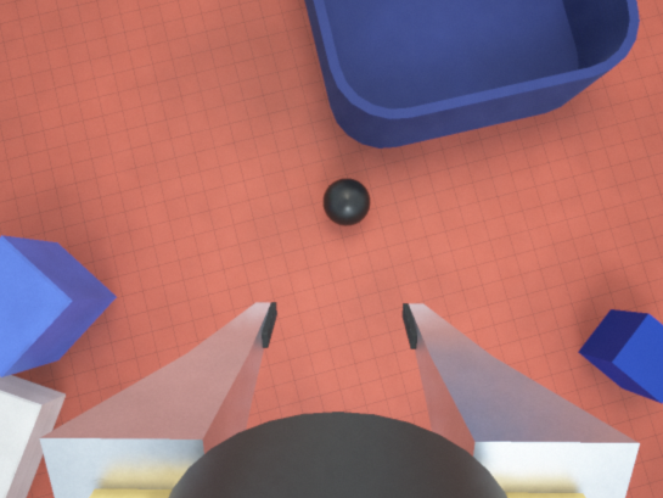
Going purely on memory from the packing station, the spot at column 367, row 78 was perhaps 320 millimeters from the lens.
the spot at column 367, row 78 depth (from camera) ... 262 millimeters
